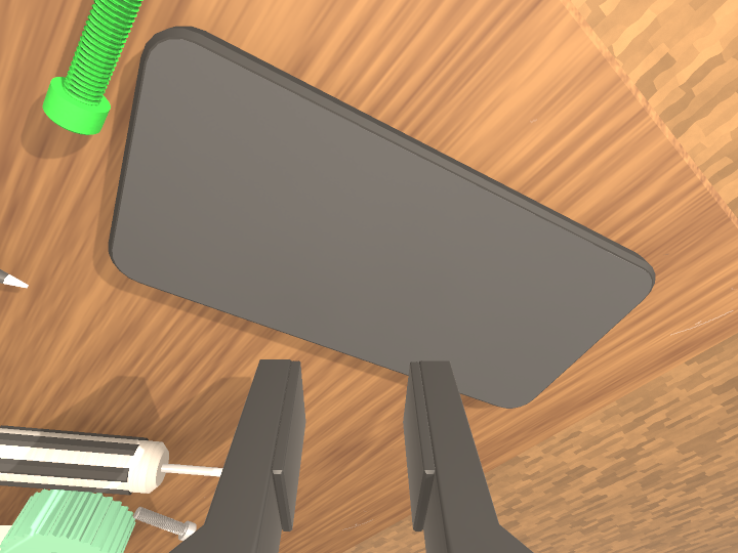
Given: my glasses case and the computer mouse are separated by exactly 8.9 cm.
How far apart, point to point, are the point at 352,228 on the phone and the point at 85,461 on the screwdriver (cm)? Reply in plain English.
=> My estimate is 15.2 cm.
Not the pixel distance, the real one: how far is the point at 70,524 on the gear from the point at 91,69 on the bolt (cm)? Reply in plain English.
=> Around 21.2 cm.
